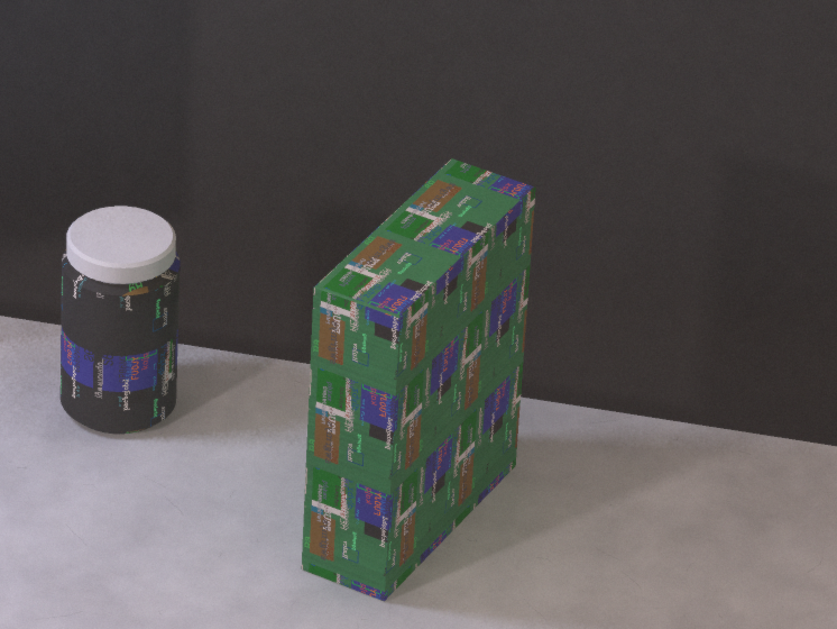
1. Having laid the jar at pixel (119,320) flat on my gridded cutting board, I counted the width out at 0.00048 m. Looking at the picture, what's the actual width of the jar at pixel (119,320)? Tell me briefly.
That 0.00048 m doesn't fit this picture. I'd estimate 0.07 m.
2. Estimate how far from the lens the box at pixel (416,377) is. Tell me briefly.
It's about 3.15 m away.
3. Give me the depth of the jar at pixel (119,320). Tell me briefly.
3.29 m or so.
